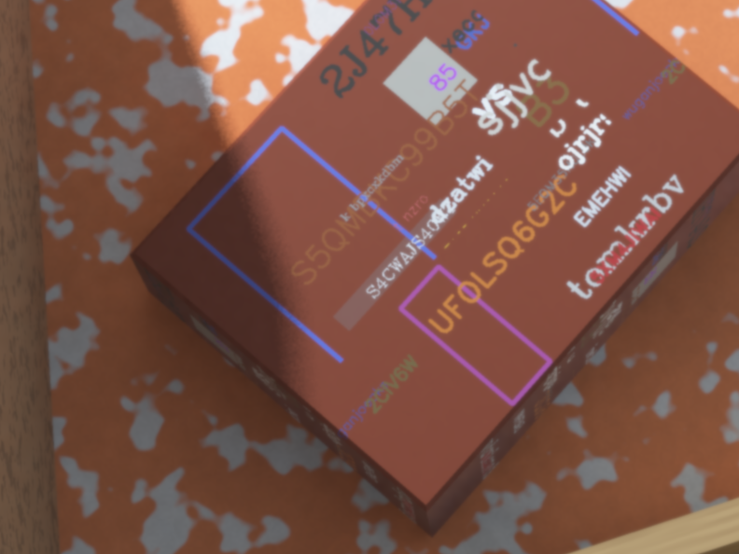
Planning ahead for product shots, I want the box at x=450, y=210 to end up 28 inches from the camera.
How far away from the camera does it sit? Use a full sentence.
The camera is separated from the box at x=450, y=210 by 20.9 inches.
